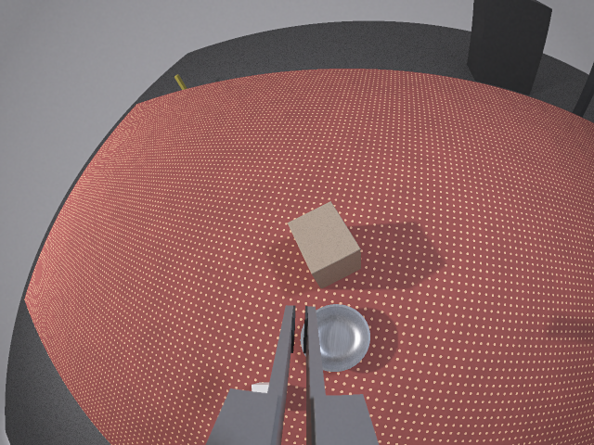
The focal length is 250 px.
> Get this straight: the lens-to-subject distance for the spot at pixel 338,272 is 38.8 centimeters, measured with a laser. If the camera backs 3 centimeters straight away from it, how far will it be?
41.8 centimeters
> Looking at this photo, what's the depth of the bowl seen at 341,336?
37.1 centimeters
